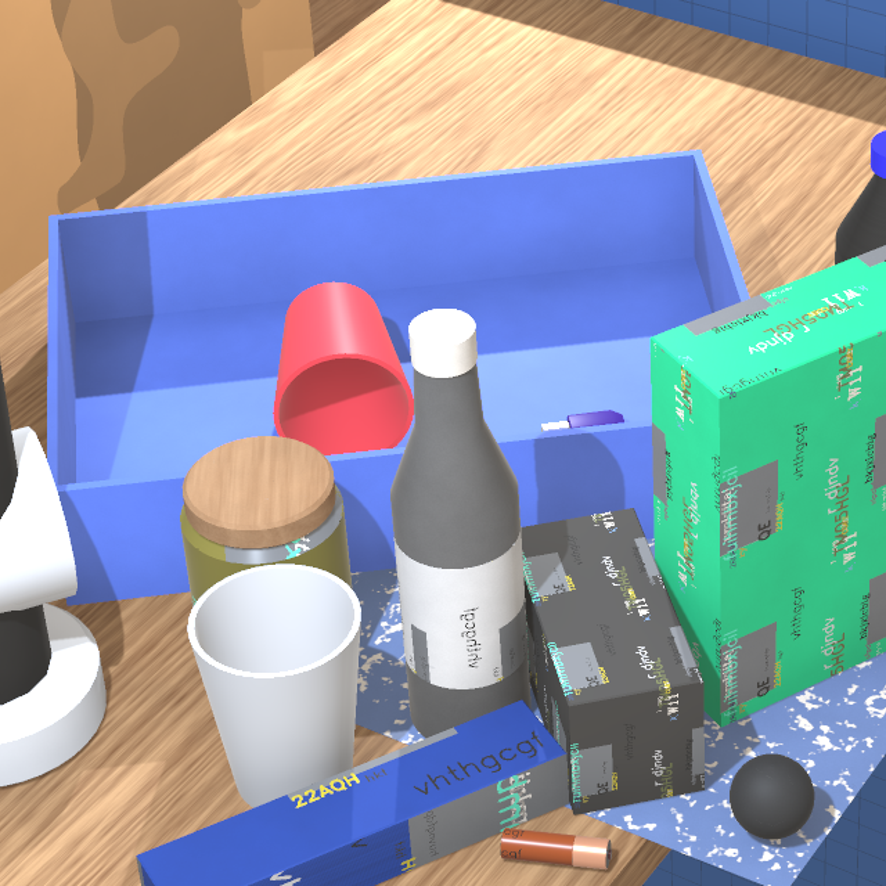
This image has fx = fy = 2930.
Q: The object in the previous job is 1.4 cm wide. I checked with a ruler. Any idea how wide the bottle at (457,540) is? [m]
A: That'd be about 0.06 m.
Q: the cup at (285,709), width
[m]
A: Around 0.07 m across.
